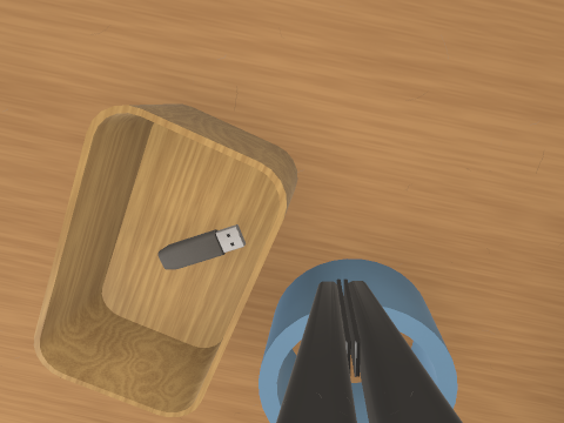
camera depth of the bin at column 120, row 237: 0.22 metres
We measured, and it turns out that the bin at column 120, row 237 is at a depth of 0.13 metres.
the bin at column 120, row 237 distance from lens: 0.13 metres
